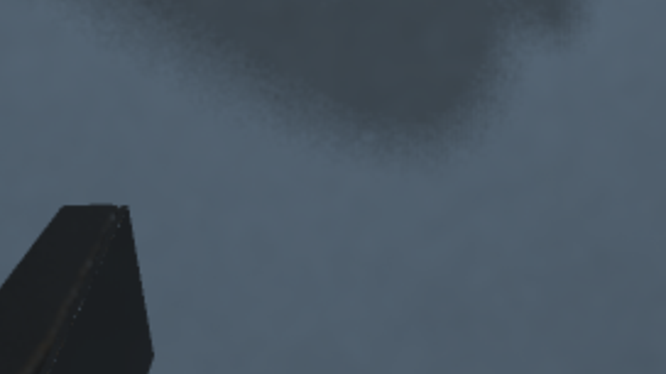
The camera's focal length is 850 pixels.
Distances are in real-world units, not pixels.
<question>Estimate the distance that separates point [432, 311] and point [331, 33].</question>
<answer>6.5 in.</answer>
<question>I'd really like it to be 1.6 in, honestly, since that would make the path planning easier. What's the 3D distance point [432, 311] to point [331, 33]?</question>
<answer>6.5 in.</answer>
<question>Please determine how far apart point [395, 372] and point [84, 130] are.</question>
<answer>8.3 in.</answer>
